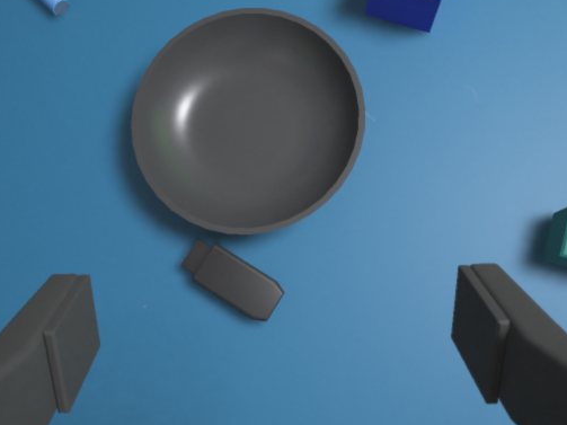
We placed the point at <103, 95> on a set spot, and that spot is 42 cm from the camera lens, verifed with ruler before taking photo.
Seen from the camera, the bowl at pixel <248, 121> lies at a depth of 40.2 cm.
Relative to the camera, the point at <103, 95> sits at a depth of 42 cm.
